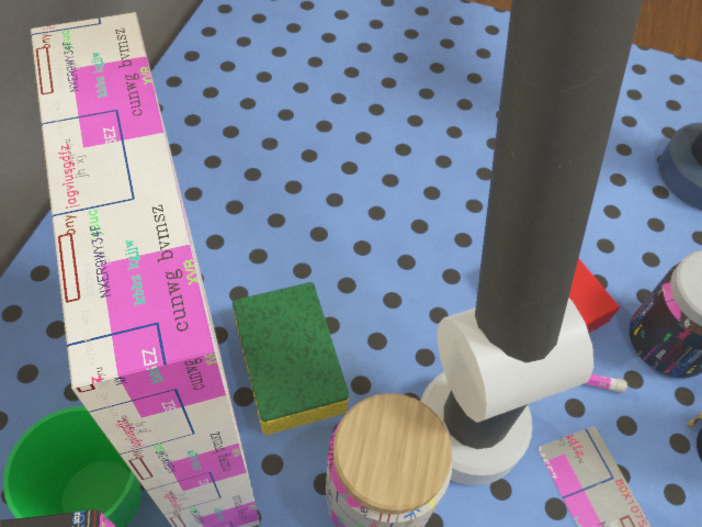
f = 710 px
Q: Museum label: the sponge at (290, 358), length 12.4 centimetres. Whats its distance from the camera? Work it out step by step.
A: Physical span ≈ 12.4 cm, as given
Opposite edges: (275, 290), (308, 422)
Span in pixels = √((308 − 275)² + (422 − 290)²) = 136 px
Depth = focal length × physical span ÷ span in pixels = 710 × 12.4 ÷ 136 = 64.7 cm
